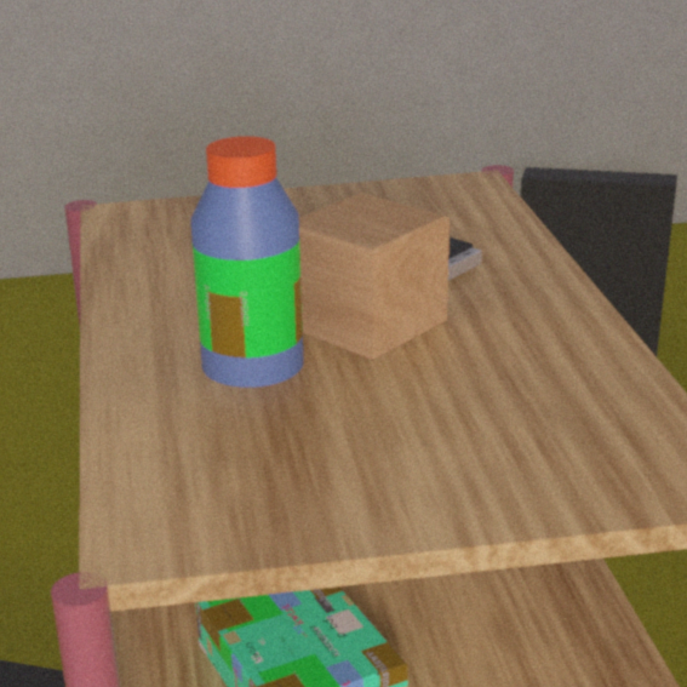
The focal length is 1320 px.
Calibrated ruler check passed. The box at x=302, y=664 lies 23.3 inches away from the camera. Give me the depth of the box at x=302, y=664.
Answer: 23.3 inches
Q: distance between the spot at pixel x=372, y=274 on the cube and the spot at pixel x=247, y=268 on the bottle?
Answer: 2.4 inches
